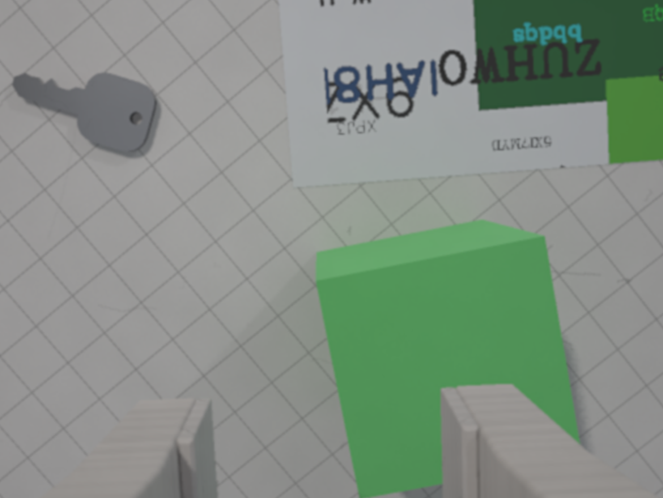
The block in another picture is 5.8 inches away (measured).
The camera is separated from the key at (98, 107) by 7.4 inches.
